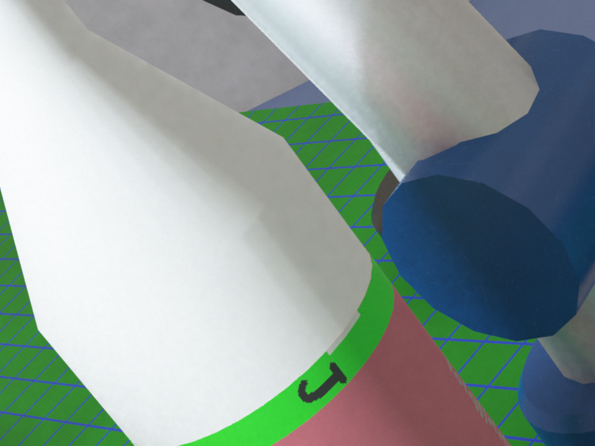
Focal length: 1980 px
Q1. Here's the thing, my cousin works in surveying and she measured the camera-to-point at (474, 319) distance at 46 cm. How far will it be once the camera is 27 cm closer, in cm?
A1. 19 cm

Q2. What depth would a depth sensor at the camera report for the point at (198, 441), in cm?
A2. about 36 cm

